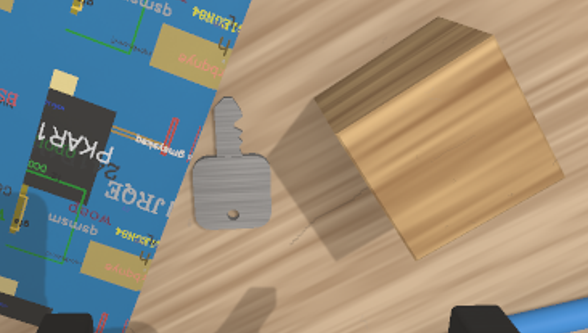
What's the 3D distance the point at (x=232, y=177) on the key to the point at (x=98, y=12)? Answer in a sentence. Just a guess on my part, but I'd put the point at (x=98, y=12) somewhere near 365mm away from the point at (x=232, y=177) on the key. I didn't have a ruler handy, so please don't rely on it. It comes to 69mm.
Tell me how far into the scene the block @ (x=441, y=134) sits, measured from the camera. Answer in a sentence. It's 168mm away.
